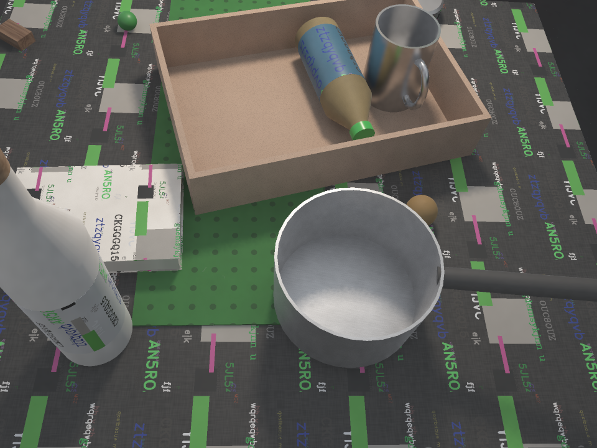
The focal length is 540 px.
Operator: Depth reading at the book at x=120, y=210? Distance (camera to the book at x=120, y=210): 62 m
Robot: I think there's been a mix-up: it looks like 62.5 cm, not 62 m.
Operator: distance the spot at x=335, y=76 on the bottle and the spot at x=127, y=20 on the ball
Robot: About 33.2 cm
